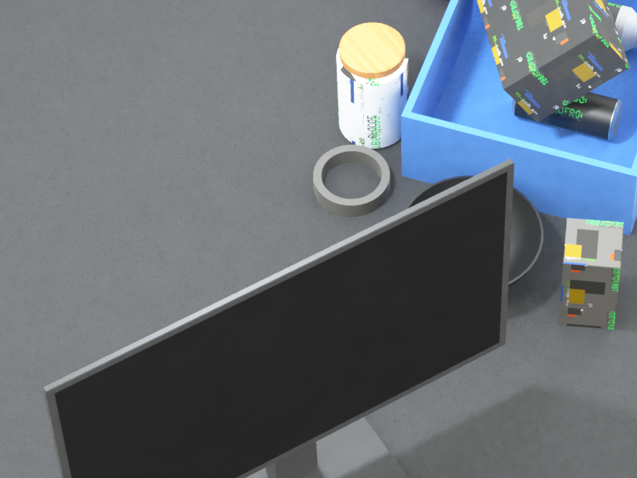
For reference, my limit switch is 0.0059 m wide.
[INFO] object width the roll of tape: 0.1 m
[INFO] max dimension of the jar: 0.17 m
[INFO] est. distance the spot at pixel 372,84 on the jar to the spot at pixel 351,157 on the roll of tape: 0.13 m
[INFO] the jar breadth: 0.09 m
